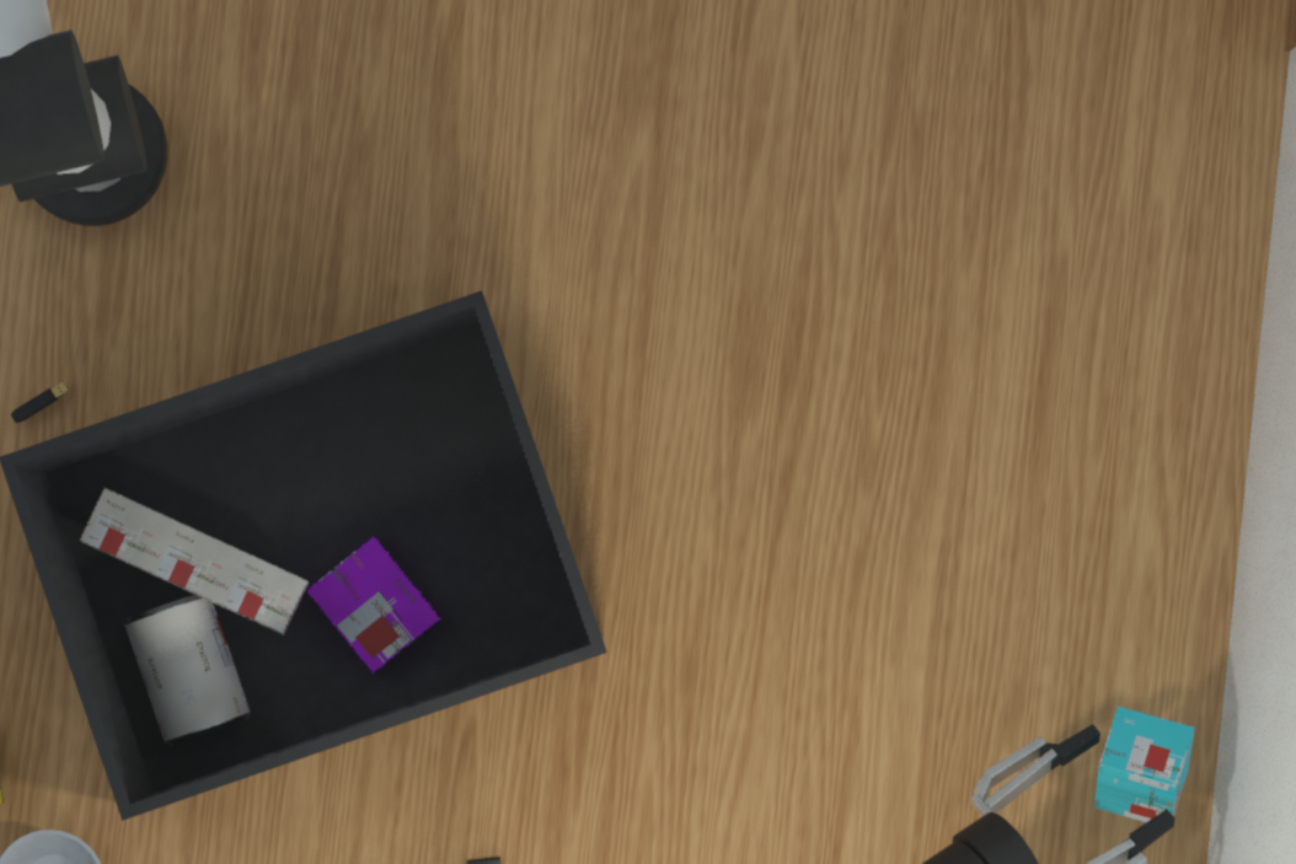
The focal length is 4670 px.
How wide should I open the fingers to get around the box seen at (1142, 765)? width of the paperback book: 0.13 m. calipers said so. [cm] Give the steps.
Distance ≈ 372.0 cm
Edges: (1101, 755), (1184, 779)
Span in pixels = √((1184 - 1101)² + (779 - 755)²) = 86 px
Actual span = distance × span in pixels / focal length = 372.0 × 86 / 4670 = 6.9 cm
